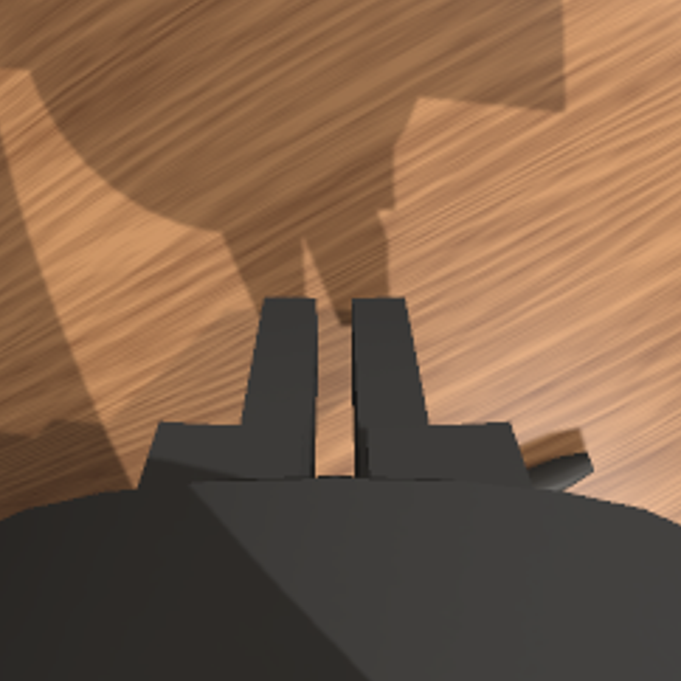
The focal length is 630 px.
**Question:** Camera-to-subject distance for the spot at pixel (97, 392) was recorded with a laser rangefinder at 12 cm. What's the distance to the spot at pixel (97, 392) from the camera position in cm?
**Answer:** 12 cm.

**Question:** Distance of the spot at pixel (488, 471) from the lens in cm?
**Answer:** 6.5 cm.

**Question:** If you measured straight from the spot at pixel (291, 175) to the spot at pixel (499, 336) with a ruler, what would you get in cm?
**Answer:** 4.5 cm.

